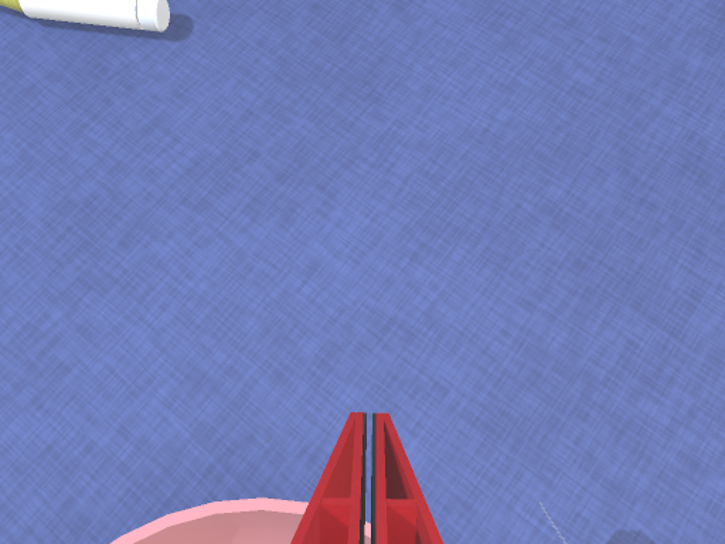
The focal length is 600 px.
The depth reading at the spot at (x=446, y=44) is 26cm.
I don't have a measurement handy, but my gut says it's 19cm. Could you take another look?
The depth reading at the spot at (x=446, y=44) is 26cm.
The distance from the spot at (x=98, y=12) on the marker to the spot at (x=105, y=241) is 10cm.
